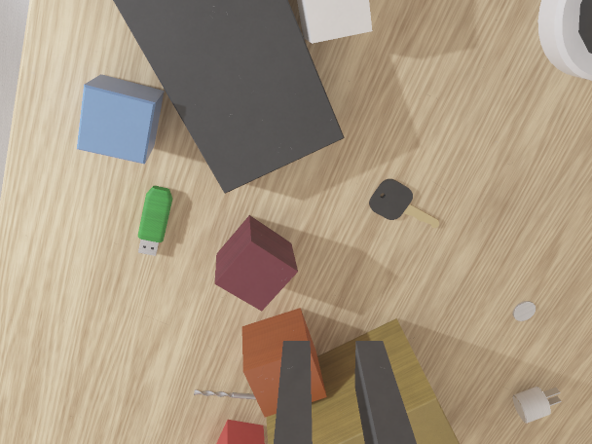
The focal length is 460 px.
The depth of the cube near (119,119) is 252 millimetres.
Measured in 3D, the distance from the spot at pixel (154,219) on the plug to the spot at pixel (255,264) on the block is 75 millimetres.
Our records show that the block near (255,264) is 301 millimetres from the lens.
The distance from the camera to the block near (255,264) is 301 millimetres.
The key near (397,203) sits 334 millimetres from the camera.
